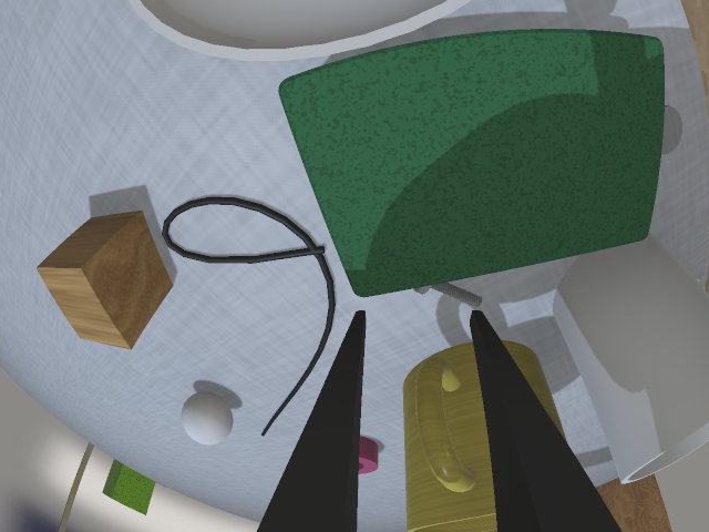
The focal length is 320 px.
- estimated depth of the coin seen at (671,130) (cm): 7.2
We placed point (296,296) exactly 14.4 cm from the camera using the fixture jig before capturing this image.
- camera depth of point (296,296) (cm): 14.4
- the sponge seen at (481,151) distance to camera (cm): 6.6
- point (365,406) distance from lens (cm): 19.9
